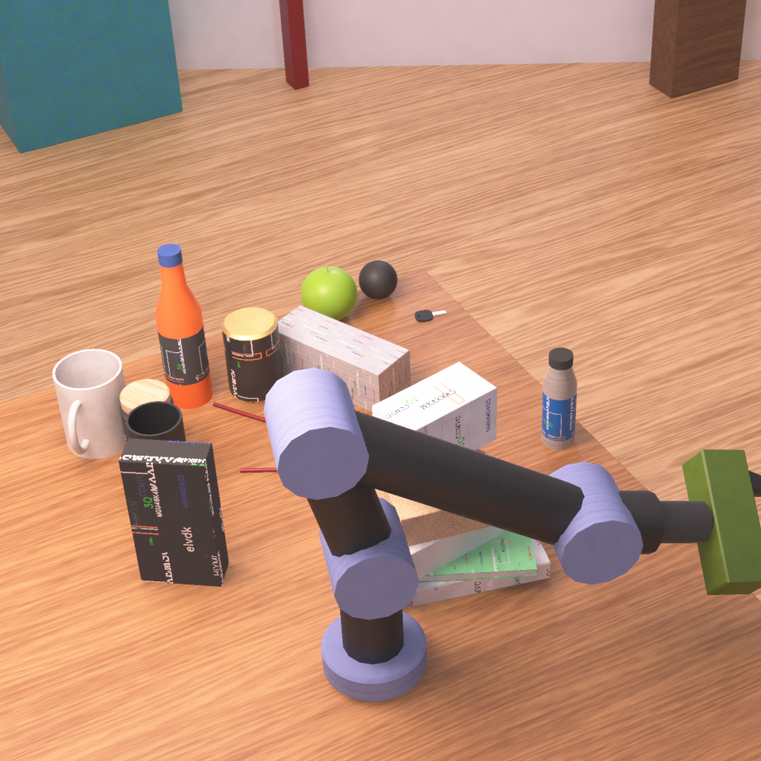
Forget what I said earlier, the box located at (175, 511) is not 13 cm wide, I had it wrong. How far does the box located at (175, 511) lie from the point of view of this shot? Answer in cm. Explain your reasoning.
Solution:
Actual size ~ 10.2 cm
Opposite edges: (129, 518), (220, 506)
Size in pixels = sqrt((220 - 129)**2 + (518 - 506)**2) = 92 px
Focal length ~ 1520 px
Distance from the camera = focal length * actual size / size in pixels = 1520 * 10.2 / 92 = 168.5 cm
